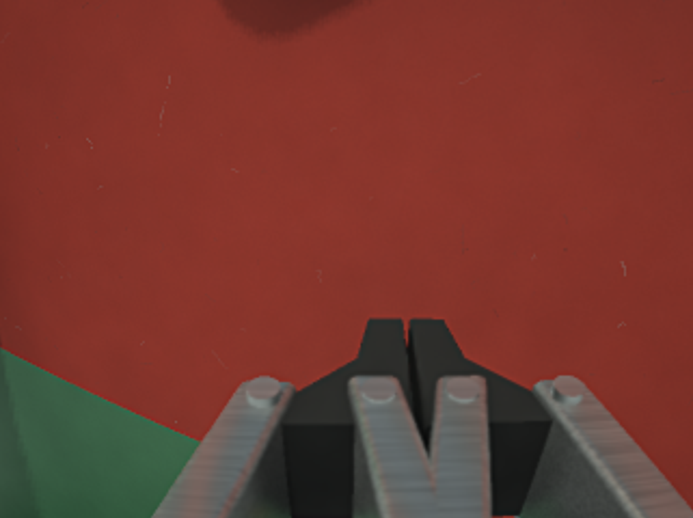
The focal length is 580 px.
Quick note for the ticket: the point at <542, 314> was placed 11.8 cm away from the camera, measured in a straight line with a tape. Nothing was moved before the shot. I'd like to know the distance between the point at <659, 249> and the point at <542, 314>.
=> 2.9 cm
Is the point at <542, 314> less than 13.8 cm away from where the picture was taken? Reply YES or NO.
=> YES
